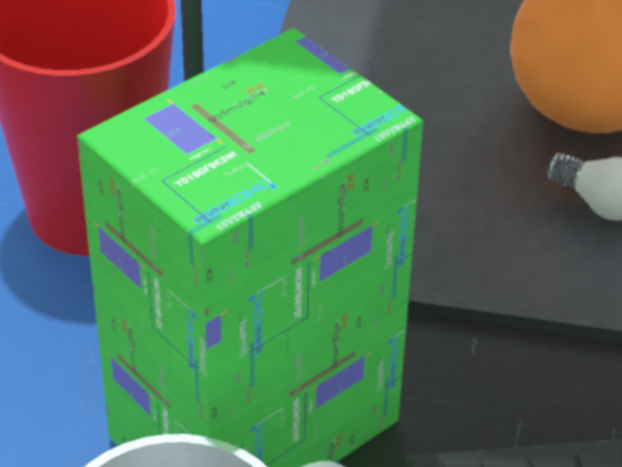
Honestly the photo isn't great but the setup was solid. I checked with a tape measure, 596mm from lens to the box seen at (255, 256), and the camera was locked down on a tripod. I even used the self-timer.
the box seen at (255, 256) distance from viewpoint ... 596mm
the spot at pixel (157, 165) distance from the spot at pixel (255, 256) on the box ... 49mm
